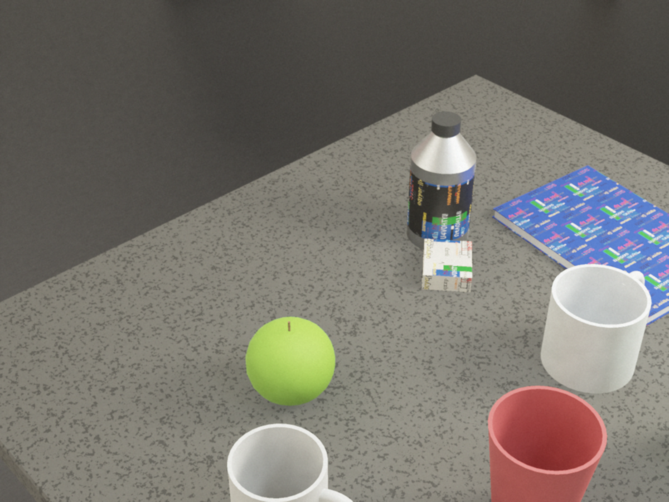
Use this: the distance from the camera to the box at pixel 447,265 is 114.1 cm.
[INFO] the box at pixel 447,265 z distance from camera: 114.1 cm
